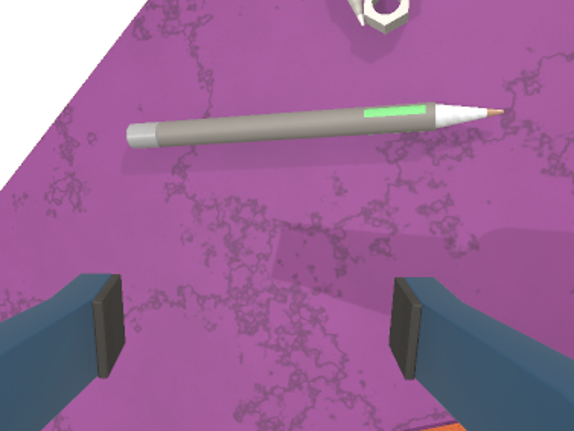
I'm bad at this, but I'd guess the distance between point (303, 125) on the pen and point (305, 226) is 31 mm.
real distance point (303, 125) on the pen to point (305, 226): 39 mm
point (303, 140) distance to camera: 214 mm
